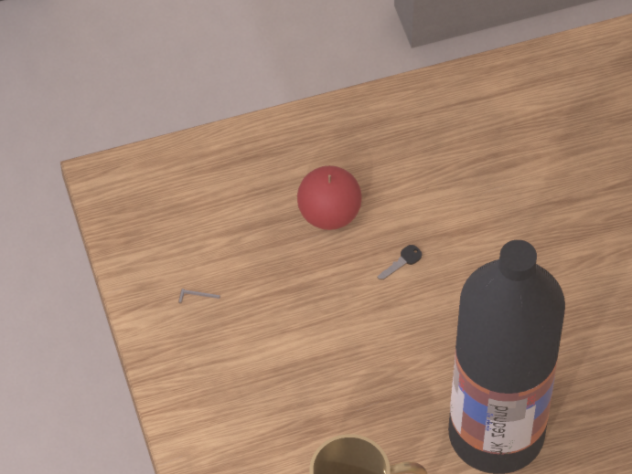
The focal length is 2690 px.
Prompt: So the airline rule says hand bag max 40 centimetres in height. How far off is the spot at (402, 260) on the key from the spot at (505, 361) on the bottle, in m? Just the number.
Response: 0.31

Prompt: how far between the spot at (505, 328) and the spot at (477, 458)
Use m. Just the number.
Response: 0.23

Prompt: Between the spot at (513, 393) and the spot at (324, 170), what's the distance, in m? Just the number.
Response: 0.35

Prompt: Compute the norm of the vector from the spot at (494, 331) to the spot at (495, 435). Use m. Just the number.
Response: 0.17

